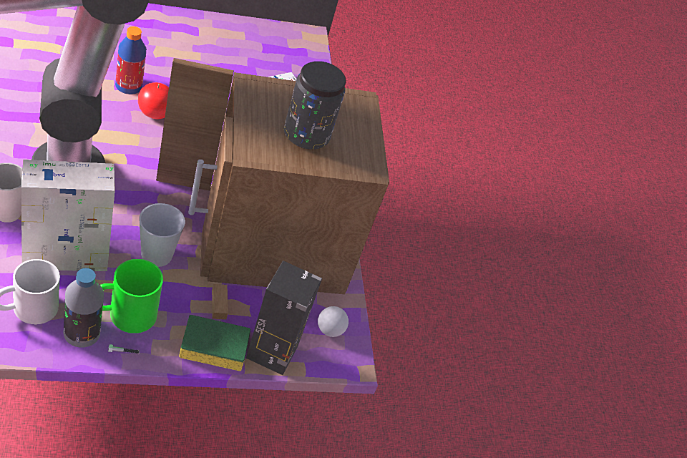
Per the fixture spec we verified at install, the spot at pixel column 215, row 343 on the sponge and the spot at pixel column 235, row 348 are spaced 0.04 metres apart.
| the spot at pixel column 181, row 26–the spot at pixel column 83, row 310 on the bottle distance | 1.05 metres |
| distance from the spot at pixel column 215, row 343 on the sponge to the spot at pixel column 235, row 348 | 0.04 metres |
